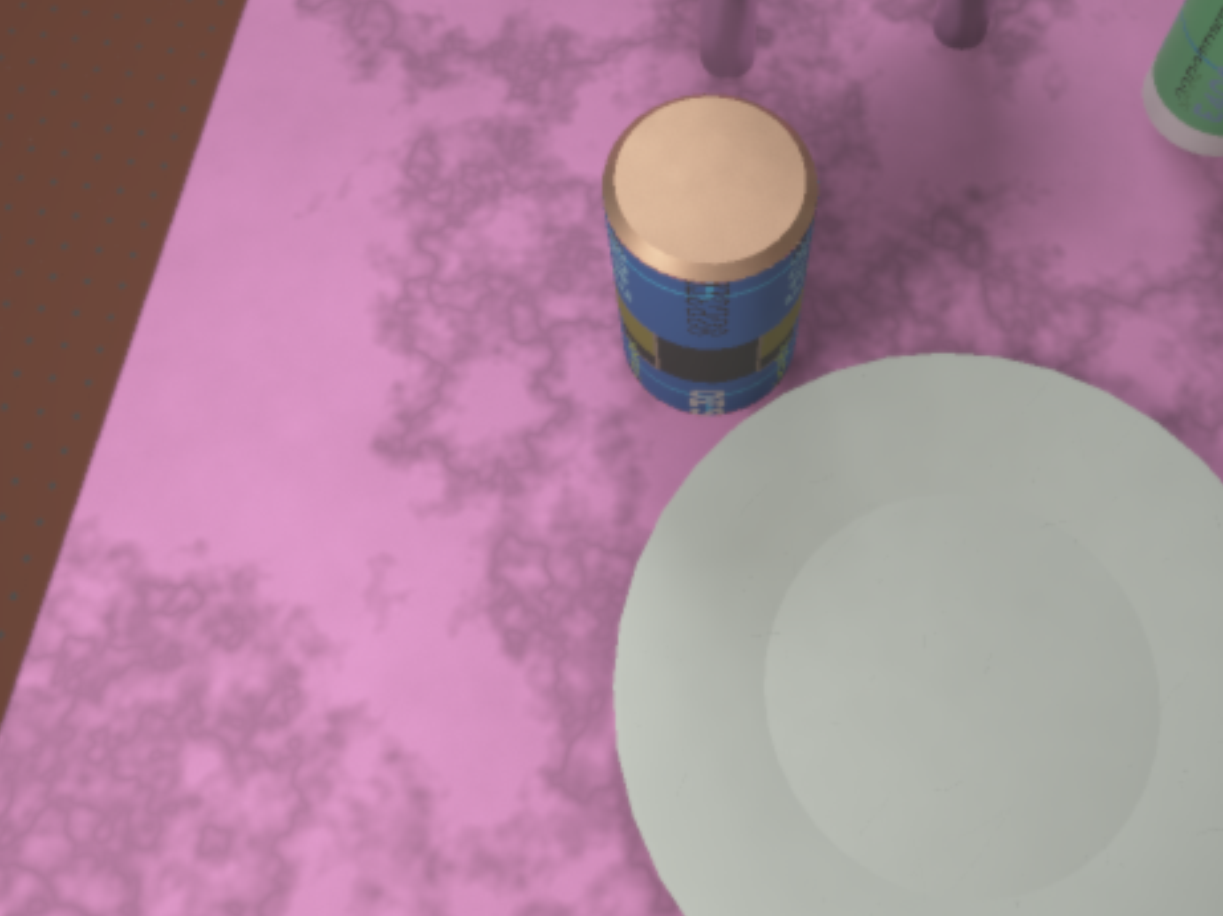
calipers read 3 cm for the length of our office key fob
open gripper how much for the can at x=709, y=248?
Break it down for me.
Distance from the camera ≈ 41.1 cm
Edge pixels: (611, 254), (807, 254)
Apparent size = 807 − 611 = 196 px
Focal length ≈ 1350 px
Actual size = distance from the camera × apparent size / focal length = 41.1 × 196 / 1350 = 6.0 cm
